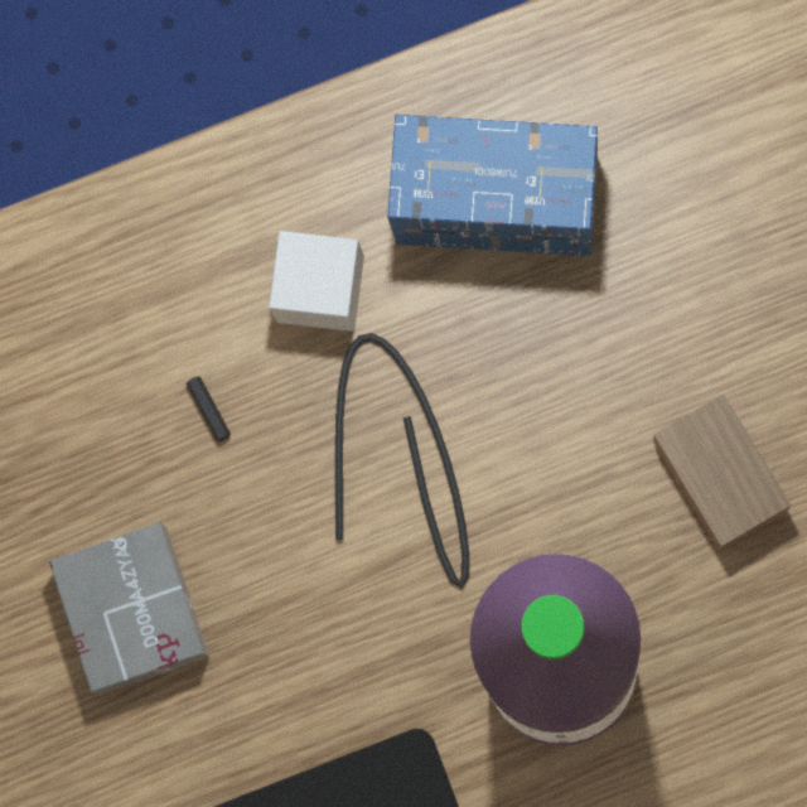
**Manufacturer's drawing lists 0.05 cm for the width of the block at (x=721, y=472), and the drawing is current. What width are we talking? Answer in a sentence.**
About 0.05 meters, going by the photo. Is 0.05 cm a typo?

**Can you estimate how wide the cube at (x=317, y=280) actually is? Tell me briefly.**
Probably around 0.05 meters.

